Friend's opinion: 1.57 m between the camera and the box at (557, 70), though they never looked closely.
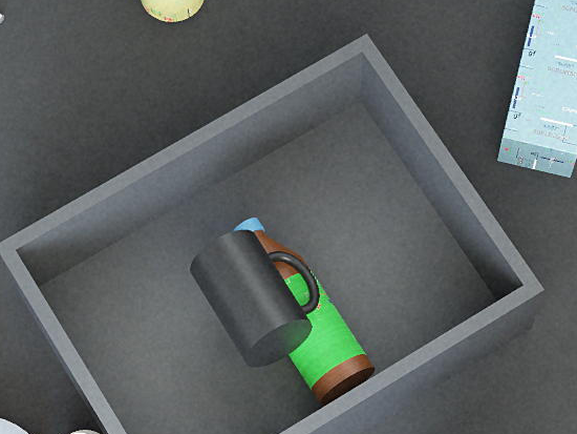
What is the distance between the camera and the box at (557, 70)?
1.91 m.
